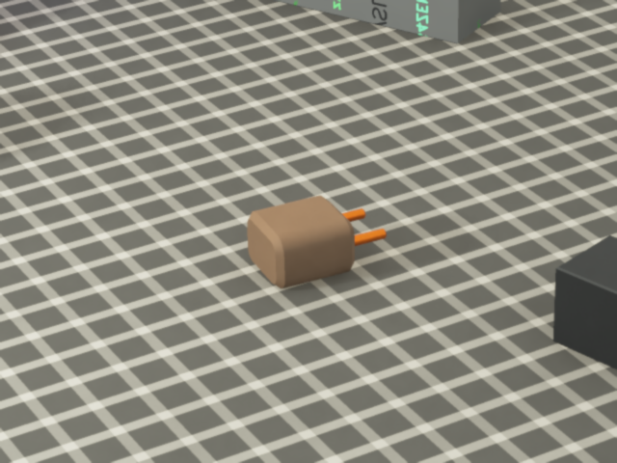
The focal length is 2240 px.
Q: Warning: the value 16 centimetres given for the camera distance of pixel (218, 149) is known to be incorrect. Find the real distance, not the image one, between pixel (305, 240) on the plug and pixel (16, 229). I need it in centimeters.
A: roughly 13.5 centimetres
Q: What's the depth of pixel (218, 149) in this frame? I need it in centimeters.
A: roughly 100.5 centimetres
